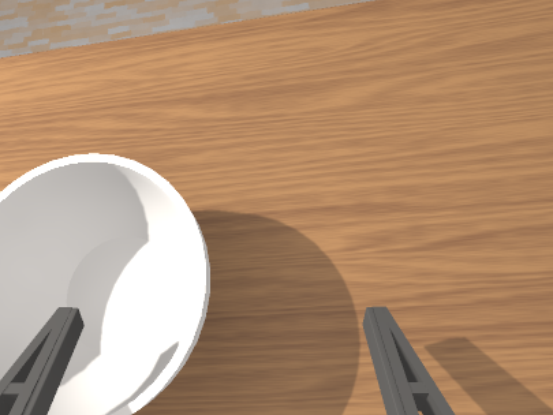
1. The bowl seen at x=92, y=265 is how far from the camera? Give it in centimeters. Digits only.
16.7
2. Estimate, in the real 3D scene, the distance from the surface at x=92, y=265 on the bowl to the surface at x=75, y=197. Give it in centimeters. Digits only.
3
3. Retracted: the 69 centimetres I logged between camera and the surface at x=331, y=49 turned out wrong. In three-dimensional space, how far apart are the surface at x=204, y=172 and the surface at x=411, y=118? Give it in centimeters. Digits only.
8.9
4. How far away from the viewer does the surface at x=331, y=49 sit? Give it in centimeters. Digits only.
18.9
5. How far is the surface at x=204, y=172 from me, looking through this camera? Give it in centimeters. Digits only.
17.8
